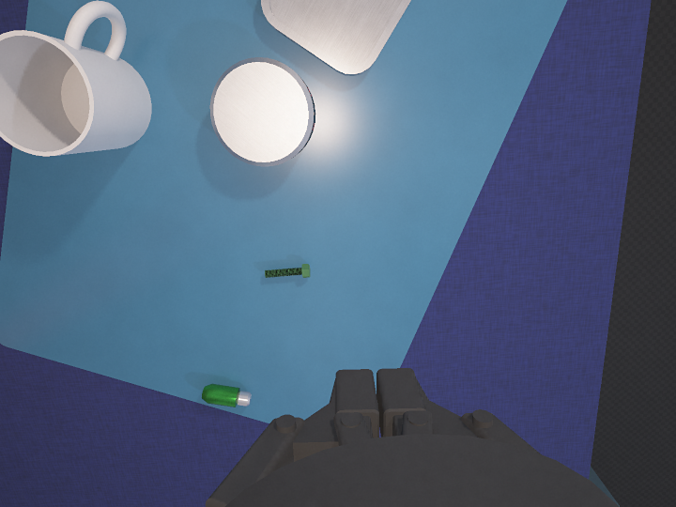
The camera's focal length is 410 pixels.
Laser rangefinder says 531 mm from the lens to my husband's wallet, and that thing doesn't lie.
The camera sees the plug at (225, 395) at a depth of 436 mm.
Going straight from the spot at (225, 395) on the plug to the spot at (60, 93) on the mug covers 323 mm.
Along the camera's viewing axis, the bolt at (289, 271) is 404 mm out.
